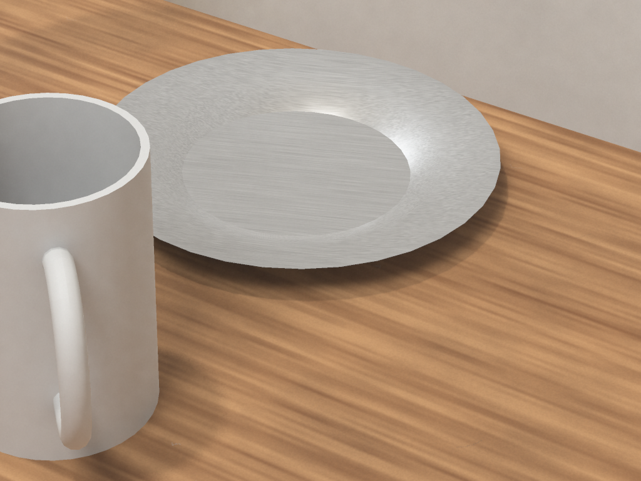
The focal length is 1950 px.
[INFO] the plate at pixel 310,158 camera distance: 81.5 centimeters
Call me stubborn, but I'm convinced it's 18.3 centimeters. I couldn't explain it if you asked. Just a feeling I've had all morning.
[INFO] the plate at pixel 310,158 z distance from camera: 81.5 centimeters
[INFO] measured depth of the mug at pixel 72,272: 60.2 centimeters
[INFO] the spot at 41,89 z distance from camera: 86.4 centimeters
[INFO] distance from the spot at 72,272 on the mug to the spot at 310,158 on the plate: 22.9 centimeters
